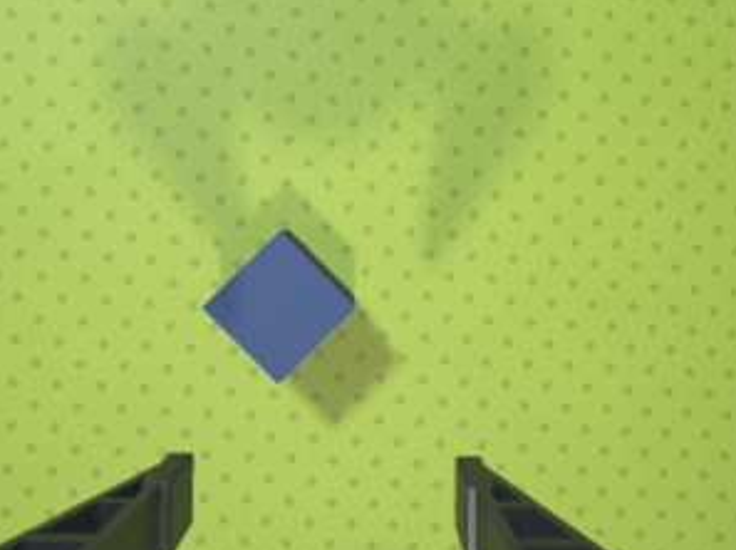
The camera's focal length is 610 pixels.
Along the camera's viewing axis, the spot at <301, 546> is 27 centimeters out.
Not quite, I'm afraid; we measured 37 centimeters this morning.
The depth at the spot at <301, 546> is 37 centimeters.
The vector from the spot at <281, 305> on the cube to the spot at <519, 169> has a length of 16 centimeters.
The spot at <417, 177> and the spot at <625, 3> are 16 centimeters apart.
